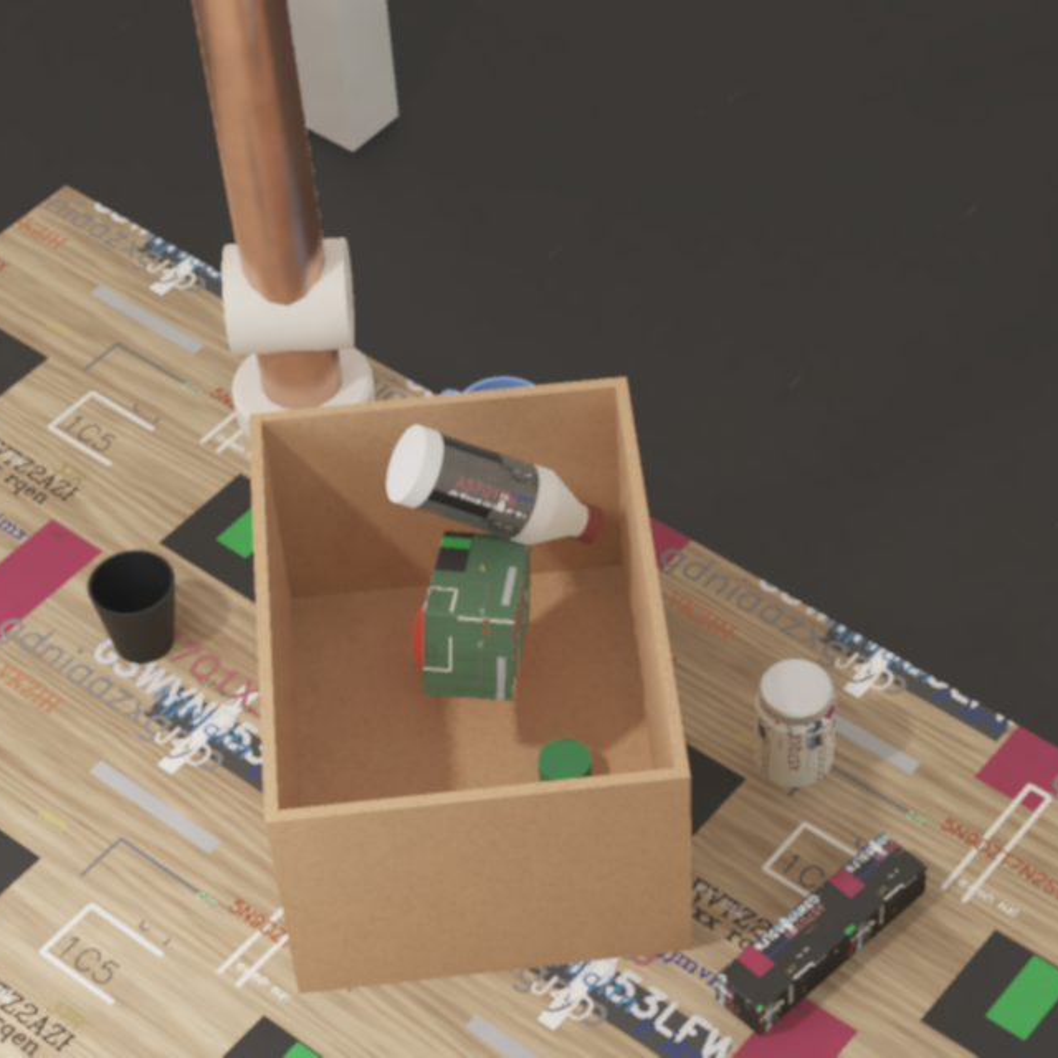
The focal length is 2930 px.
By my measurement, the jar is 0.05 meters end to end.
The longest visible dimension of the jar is 0.05 meters.
